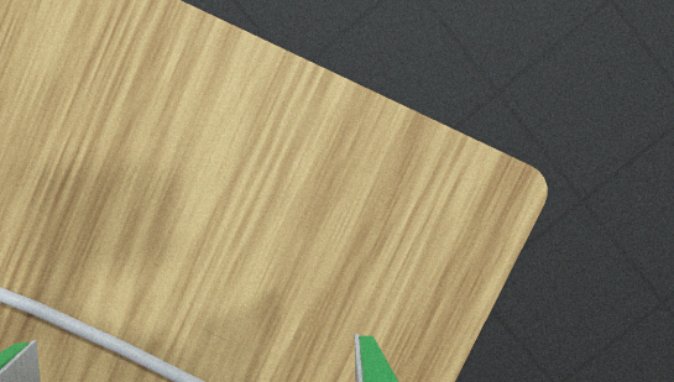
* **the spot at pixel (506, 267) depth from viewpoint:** 27.5 centimetres
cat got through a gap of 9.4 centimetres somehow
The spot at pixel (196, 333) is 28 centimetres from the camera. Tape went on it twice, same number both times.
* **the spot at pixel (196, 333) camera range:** 28 centimetres
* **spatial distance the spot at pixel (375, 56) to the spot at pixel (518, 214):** 9.1 centimetres
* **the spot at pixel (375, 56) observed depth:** 26.4 centimetres
